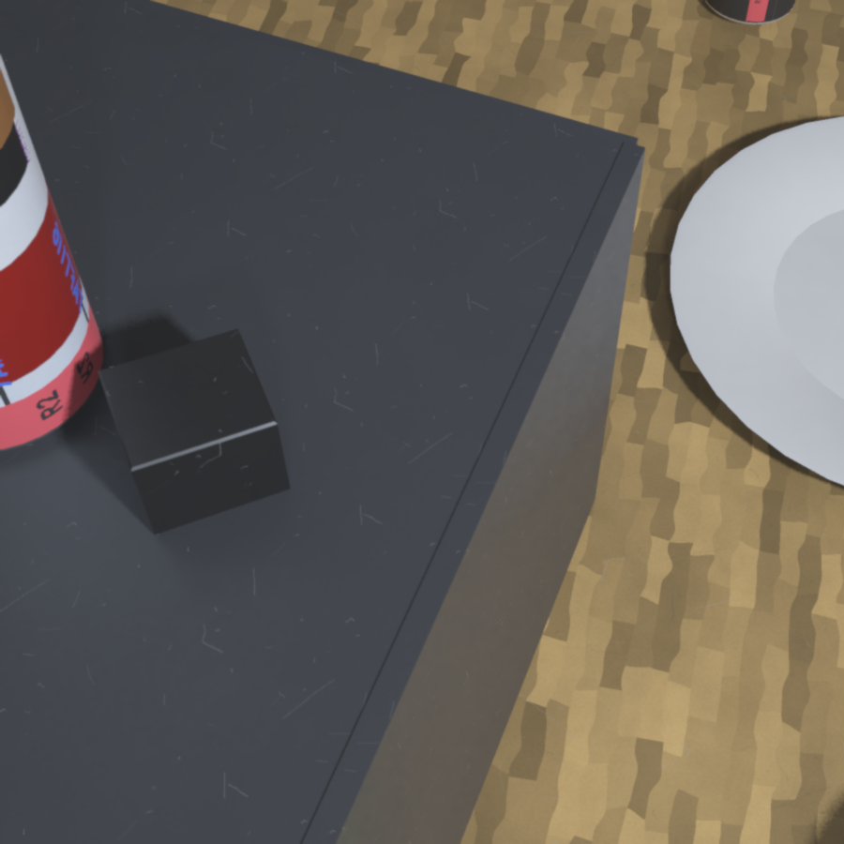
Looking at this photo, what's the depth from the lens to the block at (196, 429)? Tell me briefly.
It's 31.5 centimeters away.
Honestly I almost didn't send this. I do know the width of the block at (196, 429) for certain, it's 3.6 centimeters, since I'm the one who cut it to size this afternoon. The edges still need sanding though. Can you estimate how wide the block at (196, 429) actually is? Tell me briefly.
3.6 centimeters wide.
